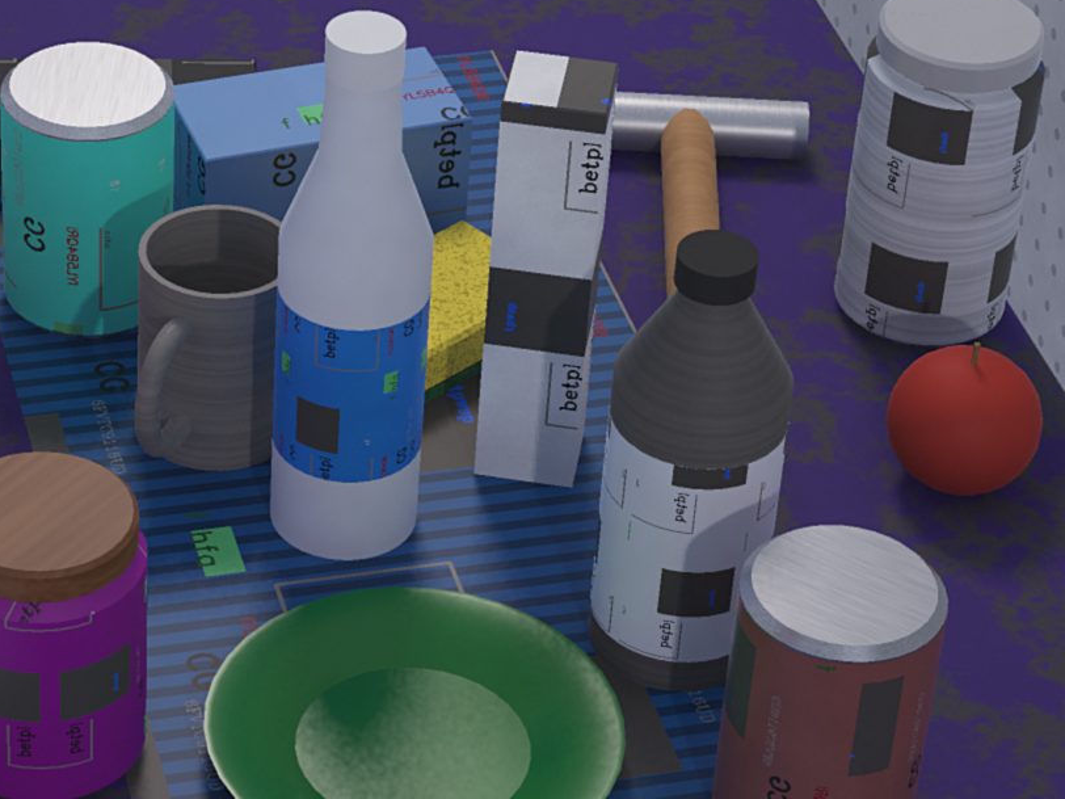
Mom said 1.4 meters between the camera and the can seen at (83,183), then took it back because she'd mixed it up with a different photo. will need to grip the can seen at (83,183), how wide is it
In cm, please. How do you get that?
Depth ≈ 159.1 cm
Endpoints: (3, 190), (172, 190)
Apparent span = 172 - 3 = 169 px
Focal length ≈ 3740 px
True span = depth × apparent span / focal length = 159.1 × 169 / 3740 = 7.2 cm
